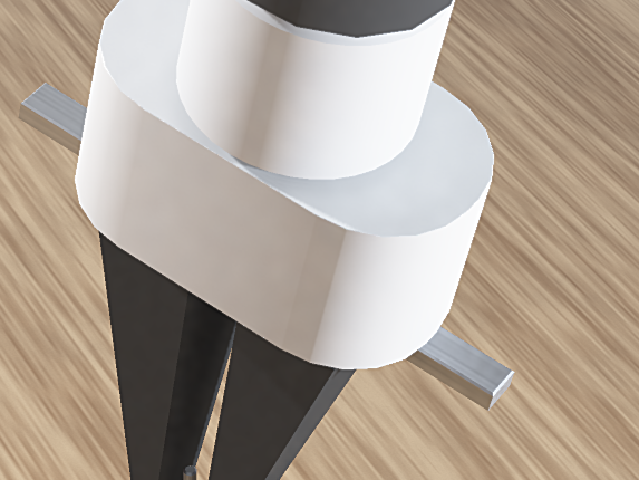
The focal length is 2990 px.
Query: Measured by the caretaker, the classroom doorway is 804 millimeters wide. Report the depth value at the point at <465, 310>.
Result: 1343 millimeters
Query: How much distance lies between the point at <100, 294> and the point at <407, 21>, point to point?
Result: 689 millimeters
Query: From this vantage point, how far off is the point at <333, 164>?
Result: 633 millimeters
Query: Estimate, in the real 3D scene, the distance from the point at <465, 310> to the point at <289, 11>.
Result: 749 millimeters
